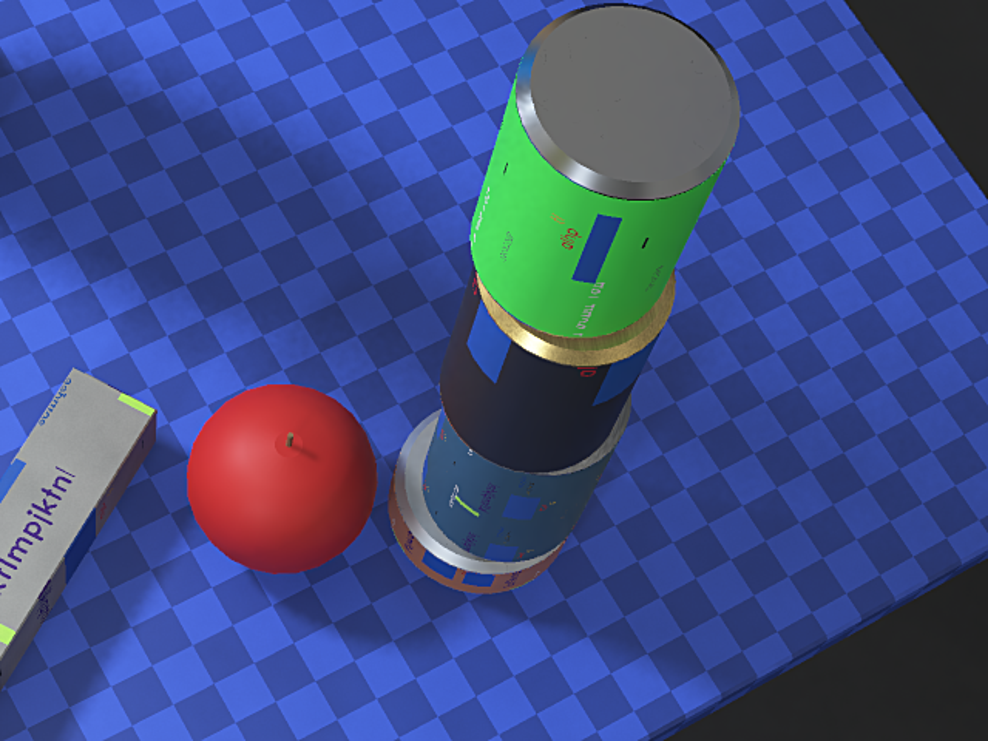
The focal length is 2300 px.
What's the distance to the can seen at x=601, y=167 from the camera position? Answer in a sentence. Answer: Its depth is about 72.5 centimetres.
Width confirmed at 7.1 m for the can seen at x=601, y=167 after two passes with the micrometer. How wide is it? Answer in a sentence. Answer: Roughly 7.1 centimetres. The 7.1 m figure must have the wrong number or unit.
